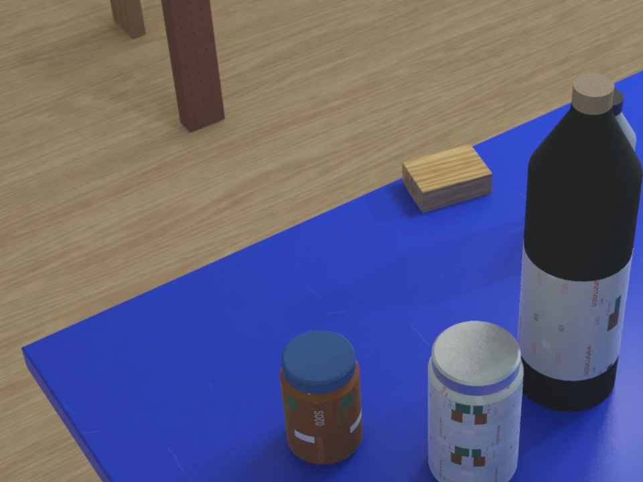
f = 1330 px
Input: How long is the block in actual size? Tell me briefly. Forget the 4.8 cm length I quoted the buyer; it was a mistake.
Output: Approximately 8.4 cm.
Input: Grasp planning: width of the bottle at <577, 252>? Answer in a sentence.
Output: It measures about 8.5 cm.
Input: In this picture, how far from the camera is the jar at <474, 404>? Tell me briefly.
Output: Estimated at 100 cm.
